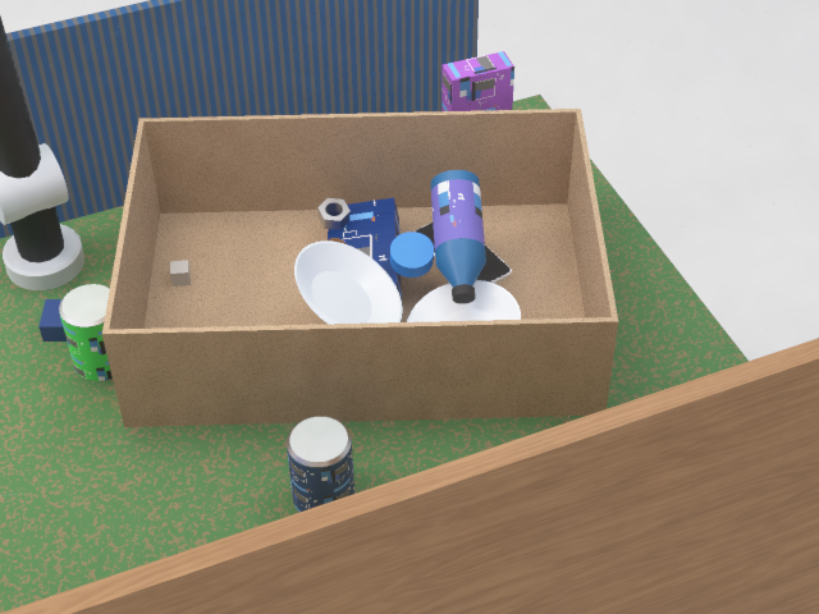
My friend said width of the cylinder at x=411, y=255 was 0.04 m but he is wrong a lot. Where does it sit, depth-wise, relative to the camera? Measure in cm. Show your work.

Real size ≈ 5.5 cm
Edges: (390, 254), (433, 254)
Apparent size = 433 - 390 = 43 px
Focal length ≈ 1420 px
Depth = focal length * real size / apparent size = 1420 * 5.5 / 43 = 181.6 cm
